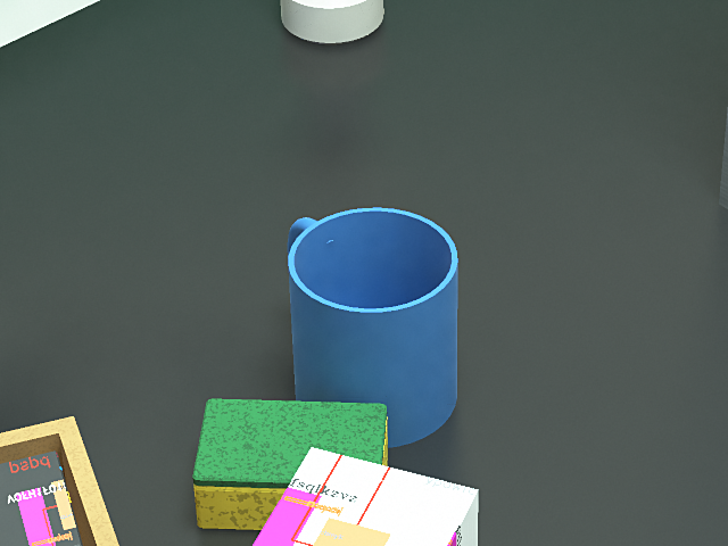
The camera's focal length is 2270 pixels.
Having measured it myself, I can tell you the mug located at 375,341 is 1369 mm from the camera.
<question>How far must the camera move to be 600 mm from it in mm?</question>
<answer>769 mm</answer>
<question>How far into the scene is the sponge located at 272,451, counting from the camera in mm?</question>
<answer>1361 mm</answer>
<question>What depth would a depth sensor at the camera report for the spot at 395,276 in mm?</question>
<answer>1464 mm</answer>
